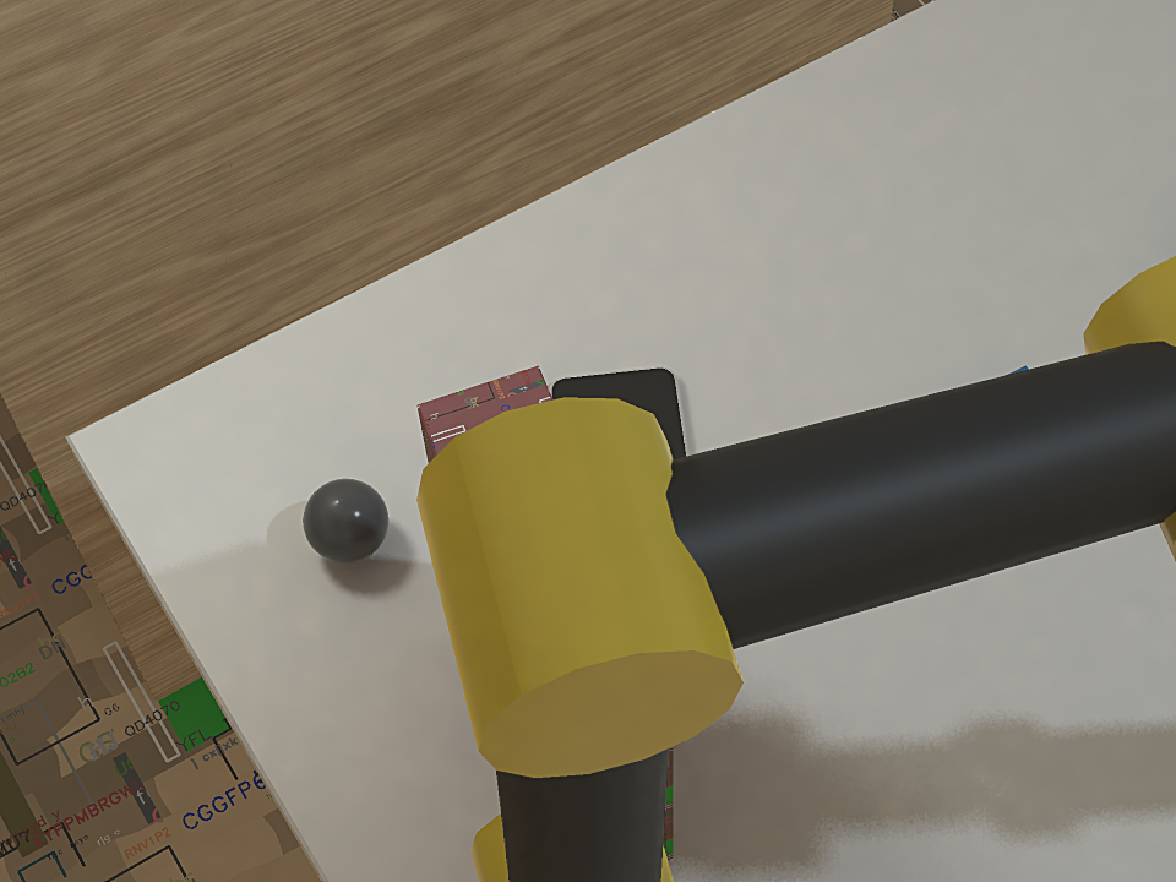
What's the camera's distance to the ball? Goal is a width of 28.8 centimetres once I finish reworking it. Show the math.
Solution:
Real size ≈ 4.4 cm
Edge pixels: (315, 550), (375, 491)
Size in pixels = √((375 - 315)² + (550 - 491)²) = 84 px
Focal length ≈ 2170 px
Distance = focal length · real size / size in pixels = 2170 · 4.4 / 84 = 113.7 cm
